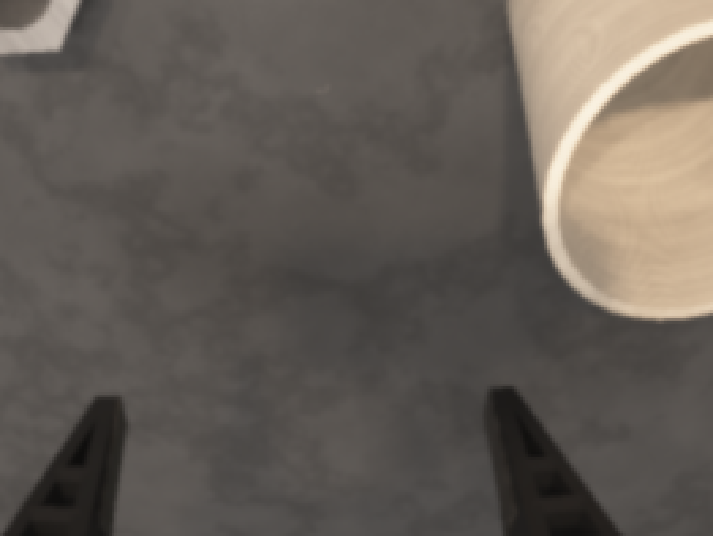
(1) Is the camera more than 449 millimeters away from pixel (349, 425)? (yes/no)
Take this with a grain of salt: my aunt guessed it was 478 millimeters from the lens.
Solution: No.
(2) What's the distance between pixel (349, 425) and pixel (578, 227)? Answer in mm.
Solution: Around 181 millimeters.
